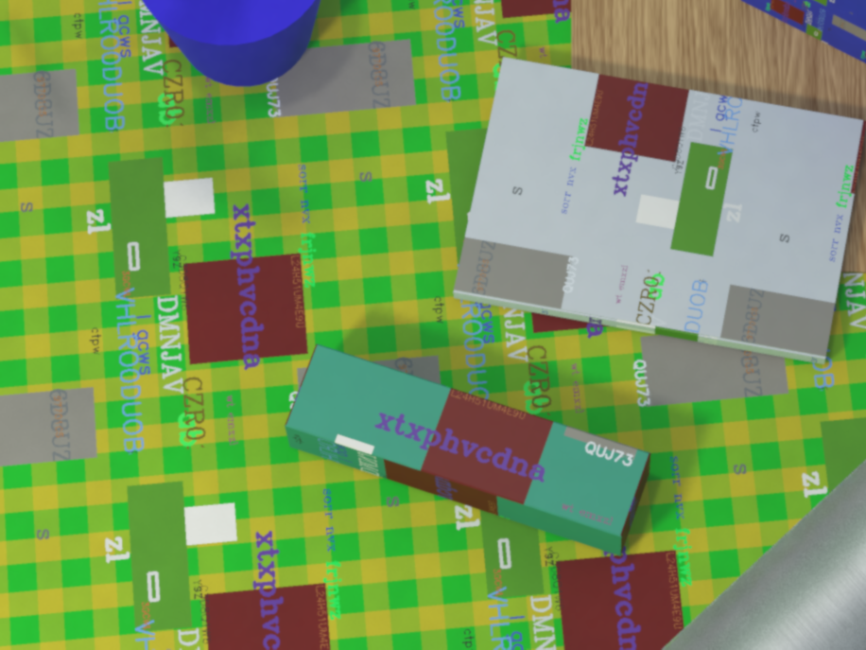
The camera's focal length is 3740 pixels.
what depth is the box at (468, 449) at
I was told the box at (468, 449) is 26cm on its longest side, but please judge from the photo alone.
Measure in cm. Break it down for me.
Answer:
True span ≈ 18.4 cm
Endpoints: (297, 393), (637, 505)
Apparent span = √((637 − 297)² + (505 − 393)²) = 358 px
Depth = focal length × true span / apparent span = 3740 × 18.4 / 358 = 192.2 cm
